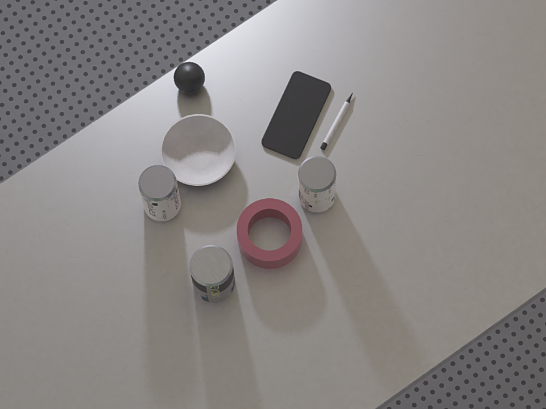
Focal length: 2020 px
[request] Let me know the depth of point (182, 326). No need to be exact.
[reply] 11 ft, roughly.
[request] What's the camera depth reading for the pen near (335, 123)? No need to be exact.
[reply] Close to 12 ft.
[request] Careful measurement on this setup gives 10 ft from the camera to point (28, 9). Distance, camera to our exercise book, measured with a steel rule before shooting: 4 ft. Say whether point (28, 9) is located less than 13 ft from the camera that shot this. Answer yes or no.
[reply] Yes.
